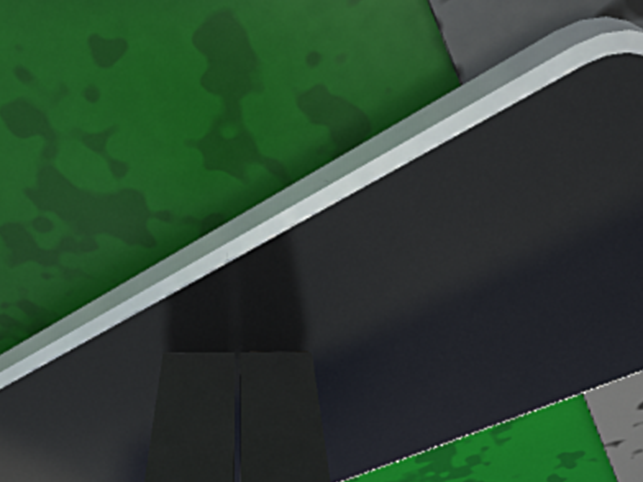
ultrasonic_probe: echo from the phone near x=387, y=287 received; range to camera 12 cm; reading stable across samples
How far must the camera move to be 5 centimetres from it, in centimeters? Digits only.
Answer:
7
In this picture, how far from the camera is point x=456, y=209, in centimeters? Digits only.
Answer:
10.9
